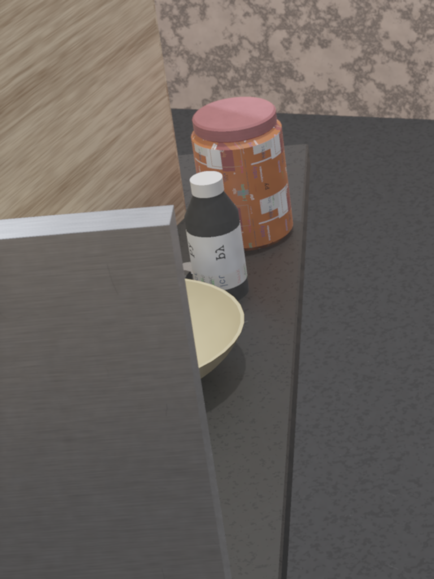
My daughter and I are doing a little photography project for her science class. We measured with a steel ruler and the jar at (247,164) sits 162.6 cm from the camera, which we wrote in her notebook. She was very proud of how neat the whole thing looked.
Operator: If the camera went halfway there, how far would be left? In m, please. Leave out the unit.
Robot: 0.813
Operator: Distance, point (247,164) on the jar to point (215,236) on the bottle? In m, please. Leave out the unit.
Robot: 0.108
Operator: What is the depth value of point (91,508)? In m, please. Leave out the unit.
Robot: 0.824
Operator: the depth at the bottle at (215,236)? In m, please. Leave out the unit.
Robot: 1.551
